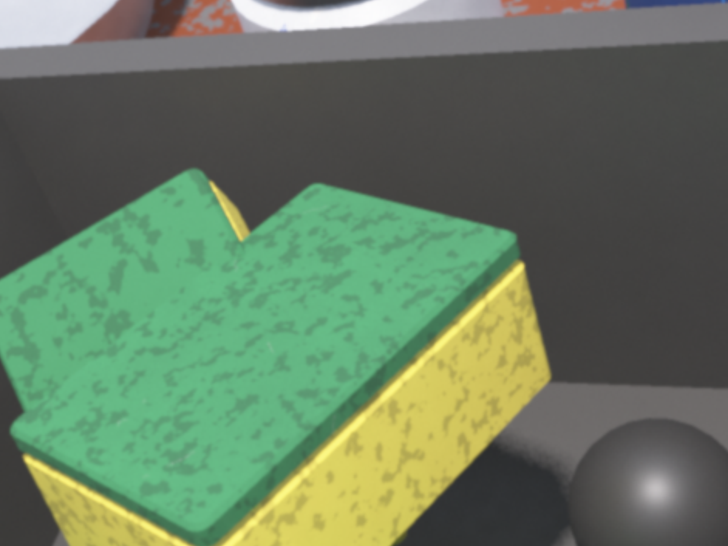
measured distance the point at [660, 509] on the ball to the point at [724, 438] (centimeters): 6.4
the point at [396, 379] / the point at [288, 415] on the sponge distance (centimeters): 2.4
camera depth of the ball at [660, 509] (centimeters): 31.8
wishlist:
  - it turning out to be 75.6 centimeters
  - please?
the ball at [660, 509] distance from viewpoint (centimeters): 31.8
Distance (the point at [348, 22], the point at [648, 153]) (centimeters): 12.3
